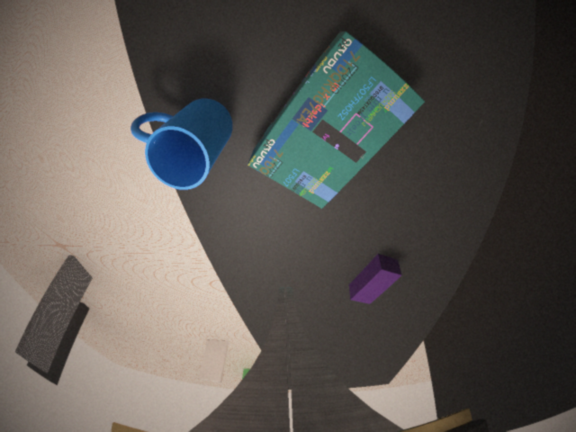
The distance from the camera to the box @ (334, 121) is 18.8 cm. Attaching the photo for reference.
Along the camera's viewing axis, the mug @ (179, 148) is 21.6 cm out.
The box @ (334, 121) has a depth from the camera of 18.8 cm.
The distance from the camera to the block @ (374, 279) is 31.6 cm.
